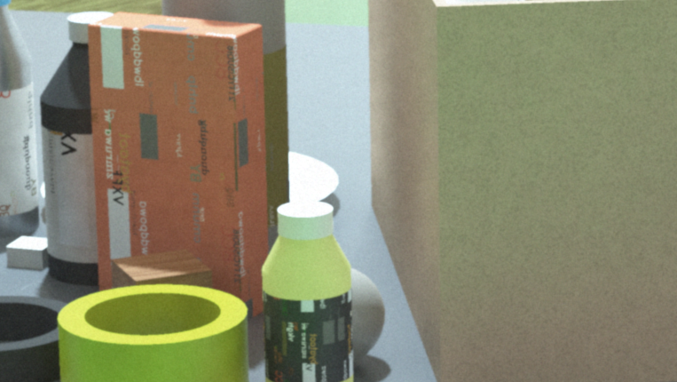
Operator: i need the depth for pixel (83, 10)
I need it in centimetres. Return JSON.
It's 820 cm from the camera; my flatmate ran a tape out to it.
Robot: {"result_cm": 820}
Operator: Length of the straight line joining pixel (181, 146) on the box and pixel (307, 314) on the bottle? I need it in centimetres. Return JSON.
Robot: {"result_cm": 27}
